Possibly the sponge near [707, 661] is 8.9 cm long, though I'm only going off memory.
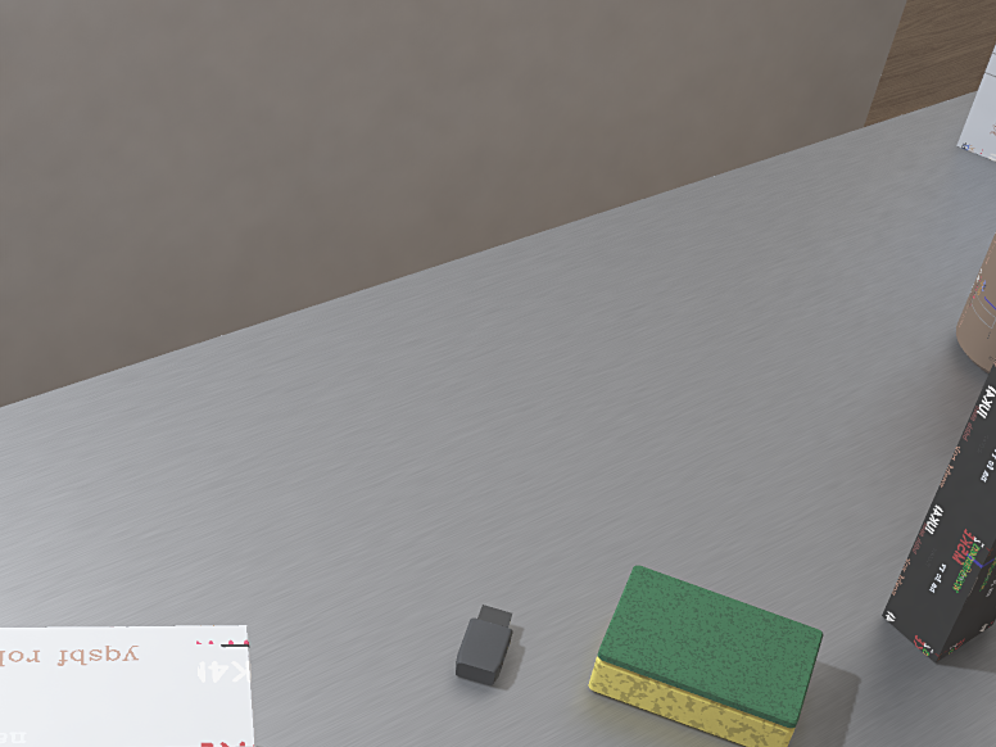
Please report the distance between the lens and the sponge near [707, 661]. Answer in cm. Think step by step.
Physical size ≈ 9.9 cm
Edge pixels: (609, 625), (804, 695)
Size in pixels = √((804 - 609)² + (695 - 625)²) = 207 px
Focal length ≈ 1880 px
Depth = focal length × physical size / size in pixels = 1880 × 9.9 / 207 = 89.9 cm
